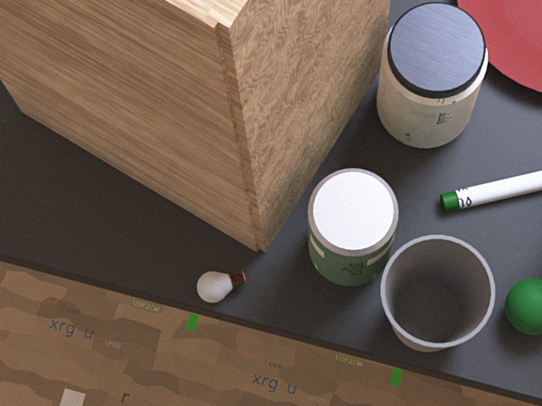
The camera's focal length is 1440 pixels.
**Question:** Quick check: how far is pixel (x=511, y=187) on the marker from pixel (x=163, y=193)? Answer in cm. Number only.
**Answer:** 28

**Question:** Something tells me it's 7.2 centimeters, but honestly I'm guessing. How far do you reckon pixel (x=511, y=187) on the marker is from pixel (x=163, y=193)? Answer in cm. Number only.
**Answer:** 28

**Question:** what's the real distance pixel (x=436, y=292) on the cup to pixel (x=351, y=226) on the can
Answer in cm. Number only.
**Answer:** 14

